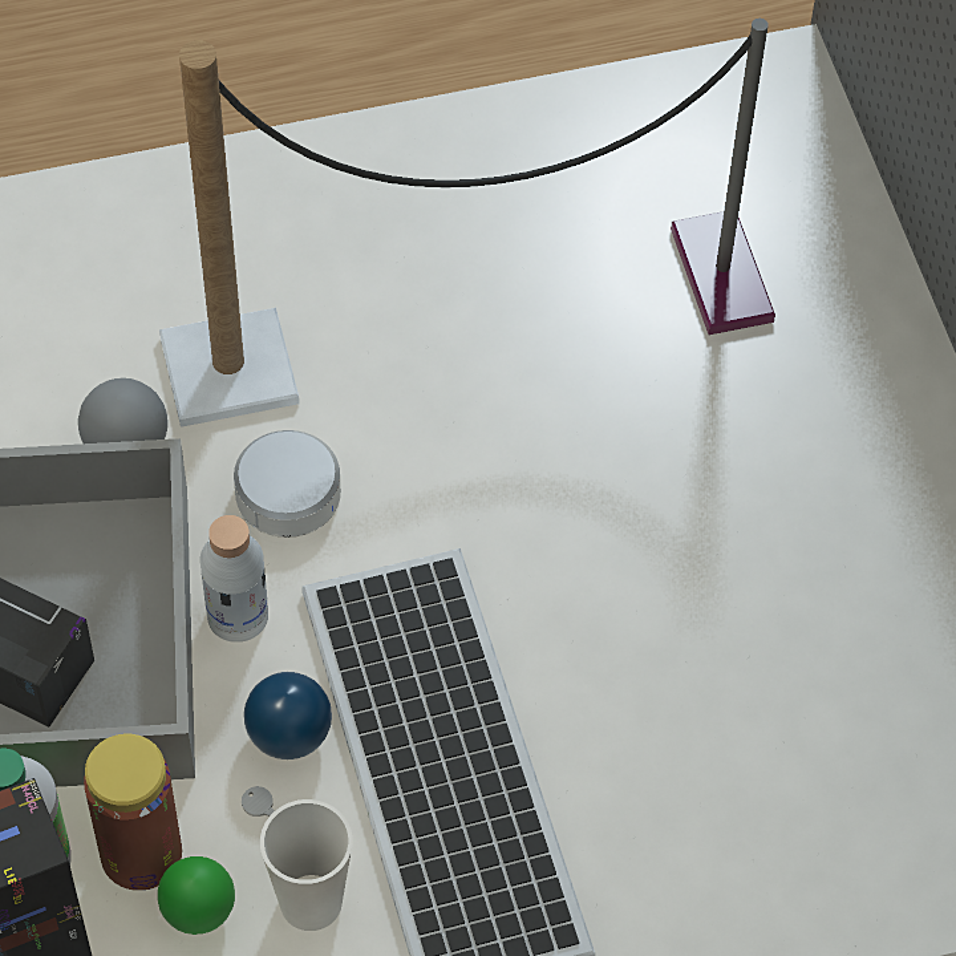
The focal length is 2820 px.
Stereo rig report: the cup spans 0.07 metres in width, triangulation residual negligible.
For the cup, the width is 0.07 metres.
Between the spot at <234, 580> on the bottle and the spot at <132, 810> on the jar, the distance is 0.26 metres.
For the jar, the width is 0.07 metres.
